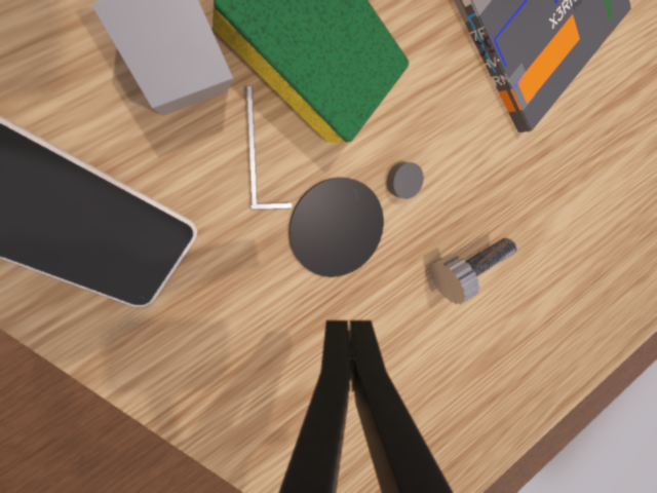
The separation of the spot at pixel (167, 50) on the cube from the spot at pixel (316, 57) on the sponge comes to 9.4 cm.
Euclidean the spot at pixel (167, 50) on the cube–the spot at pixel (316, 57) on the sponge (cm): 9.4
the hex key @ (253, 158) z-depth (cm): 24.5
